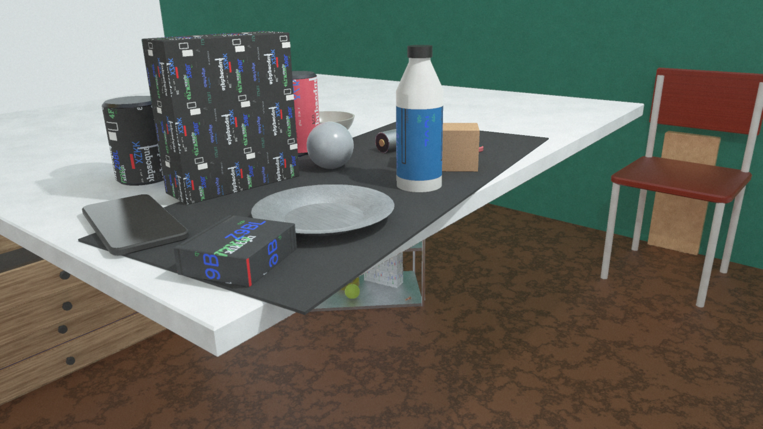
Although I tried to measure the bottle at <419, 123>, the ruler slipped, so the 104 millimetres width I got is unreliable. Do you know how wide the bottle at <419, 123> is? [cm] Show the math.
Distance ≈ 70.4 cm
Edge pixels: (396, 118), (442, 118)
Apparent span = 442 - 396 = 46 px
Focal length ≈ 580 px
True span = distance · apparent span / focal length = 70.4 · 46 / 580 = 5.6 cm
